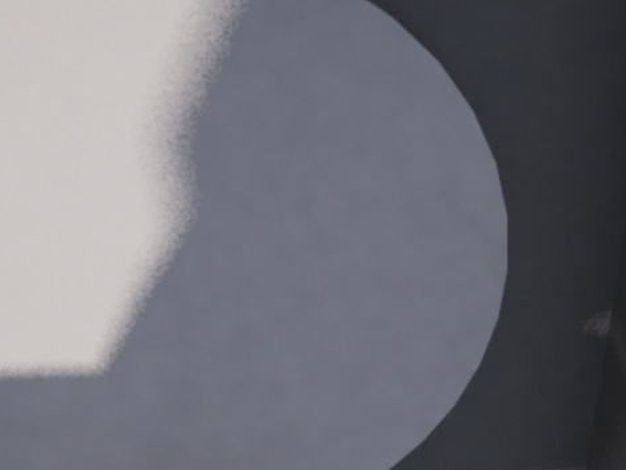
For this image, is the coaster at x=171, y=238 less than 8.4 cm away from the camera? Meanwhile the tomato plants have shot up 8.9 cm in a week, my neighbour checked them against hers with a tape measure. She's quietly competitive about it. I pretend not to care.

No

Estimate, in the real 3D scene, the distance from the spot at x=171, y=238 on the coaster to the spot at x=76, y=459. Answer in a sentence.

My estimate is 3.9 cm.

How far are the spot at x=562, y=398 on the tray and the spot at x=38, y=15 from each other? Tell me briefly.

Somewhere around 9.1 cm.

